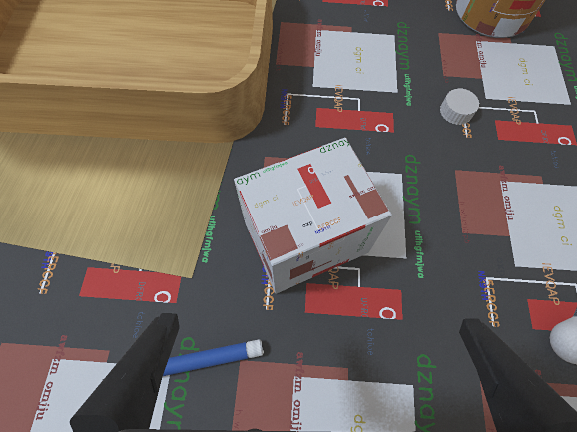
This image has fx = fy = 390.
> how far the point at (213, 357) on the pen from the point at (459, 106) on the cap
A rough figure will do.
Measured point to point, the point at (213, 357) on the pen and the point at (459, 106) on the cap are 0.27 m apart.
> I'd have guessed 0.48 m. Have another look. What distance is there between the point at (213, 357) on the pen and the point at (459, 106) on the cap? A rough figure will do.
The distance from the point at (213, 357) on the pen to the point at (459, 106) on the cap is 0.27 m.
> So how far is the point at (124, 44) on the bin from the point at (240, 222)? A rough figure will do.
From the point at (124, 44) on the bin to the point at (240, 222) it is 0.21 m.
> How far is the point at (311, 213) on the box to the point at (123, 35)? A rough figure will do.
The segment joining the point at (311, 213) on the box and the point at (123, 35) has a length of 0.28 m.
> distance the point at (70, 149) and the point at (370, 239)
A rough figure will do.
In the real scene, the point at (70, 149) and the point at (370, 239) are separated by 0.25 m, point to point.
